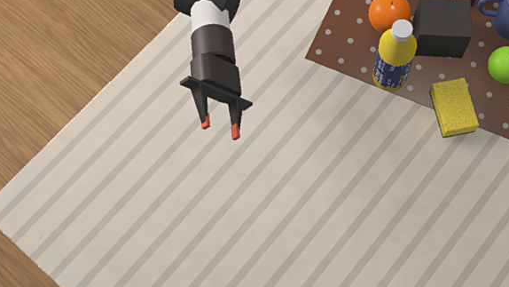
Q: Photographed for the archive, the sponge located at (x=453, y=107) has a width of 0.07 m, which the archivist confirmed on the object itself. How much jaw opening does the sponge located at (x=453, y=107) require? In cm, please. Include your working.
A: True size = 7.0 cm (from the question)
There's nothing to calculate: the width is 7.0 cm.
